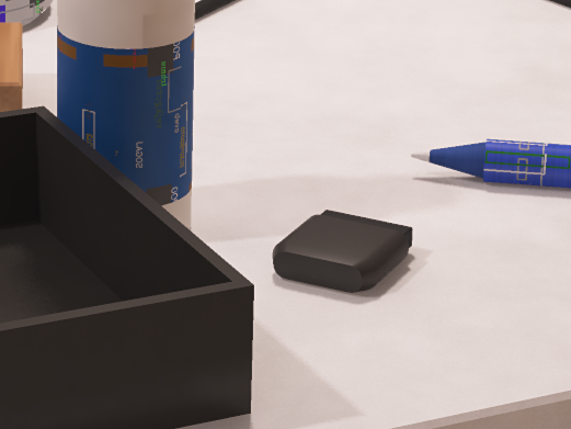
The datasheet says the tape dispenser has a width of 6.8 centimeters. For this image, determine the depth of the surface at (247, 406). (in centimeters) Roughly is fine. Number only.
89
